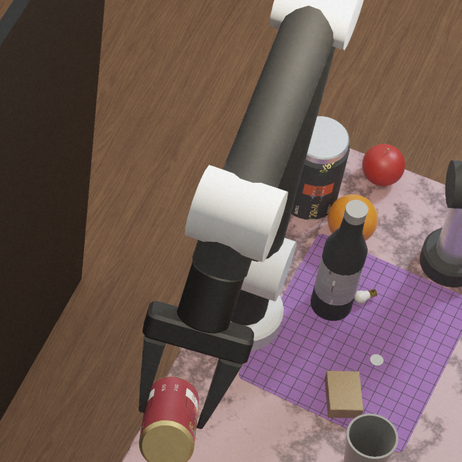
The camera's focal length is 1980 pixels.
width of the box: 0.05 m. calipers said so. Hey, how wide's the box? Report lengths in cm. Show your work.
Physical size ≈ 5.0 cm (your figure)
No estimate is needed, so the answer is 5.0 cm.
